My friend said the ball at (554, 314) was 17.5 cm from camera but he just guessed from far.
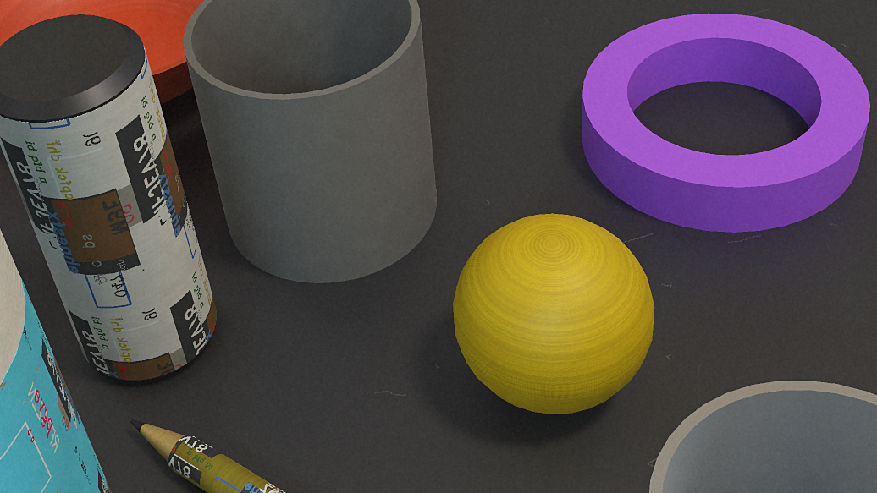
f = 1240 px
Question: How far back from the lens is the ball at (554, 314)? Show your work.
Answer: True span ≈ 6.4 cm
Endpoints: (454, 314), (653, 314)
Span in the image = 653 - 454 = 199 px
Distance = focal length · true span / span in the image = 1240 · 6.4 / 199 = 39.9 cm
